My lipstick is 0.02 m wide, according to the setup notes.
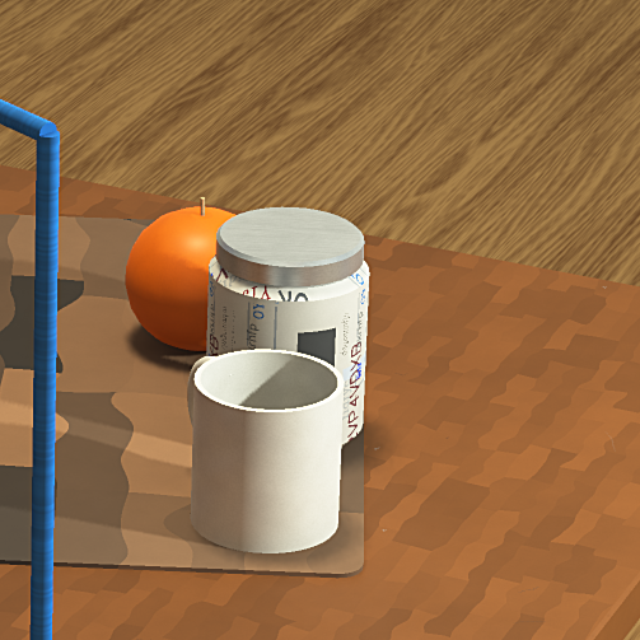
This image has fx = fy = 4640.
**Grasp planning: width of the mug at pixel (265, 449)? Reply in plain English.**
The true width of the mug at pixel (265, 449) is 0.07 m.

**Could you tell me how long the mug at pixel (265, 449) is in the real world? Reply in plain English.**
The true length of the mug at pixel (265, 449), not its pixel size, is 0.11 m.

